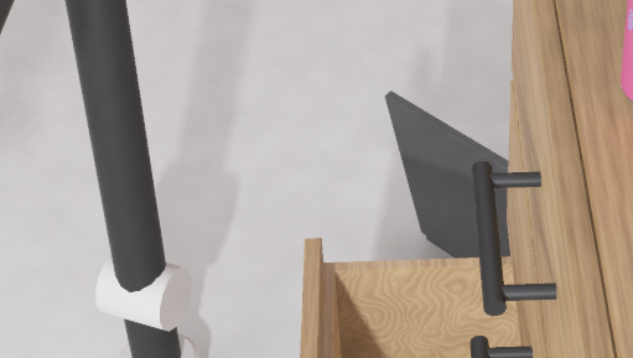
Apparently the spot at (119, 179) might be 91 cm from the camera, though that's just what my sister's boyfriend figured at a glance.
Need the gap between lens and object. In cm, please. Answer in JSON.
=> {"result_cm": 113.5}
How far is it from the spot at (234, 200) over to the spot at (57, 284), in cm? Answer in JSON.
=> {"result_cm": 19.3}
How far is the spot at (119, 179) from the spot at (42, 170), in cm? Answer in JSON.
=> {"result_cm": 42.8}
